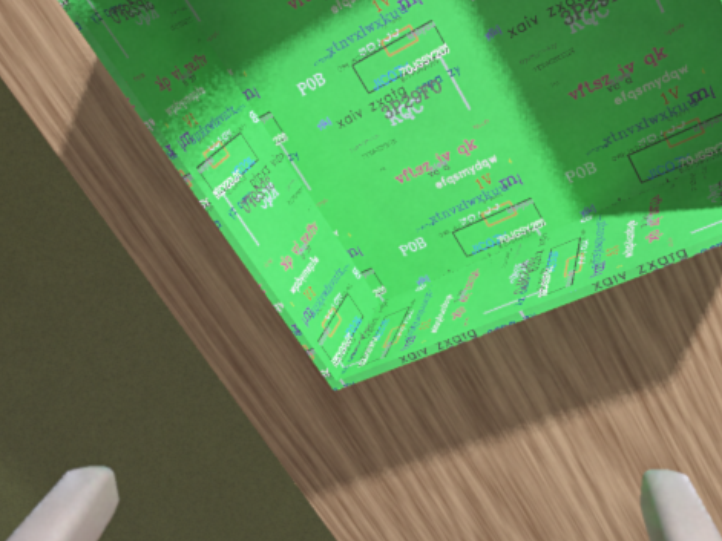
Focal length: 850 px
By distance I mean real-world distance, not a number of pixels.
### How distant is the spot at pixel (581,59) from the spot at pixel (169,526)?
1.579 m

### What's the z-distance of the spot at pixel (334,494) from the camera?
0.584 m

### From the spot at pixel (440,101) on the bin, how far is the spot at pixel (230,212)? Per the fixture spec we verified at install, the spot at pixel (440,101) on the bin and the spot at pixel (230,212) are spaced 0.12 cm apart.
I think there's been a mix-up: it looks like 0.116 m, not 0.12 cm.

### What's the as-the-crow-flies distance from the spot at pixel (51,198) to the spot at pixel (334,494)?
1.022 m

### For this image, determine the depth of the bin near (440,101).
0.425 m

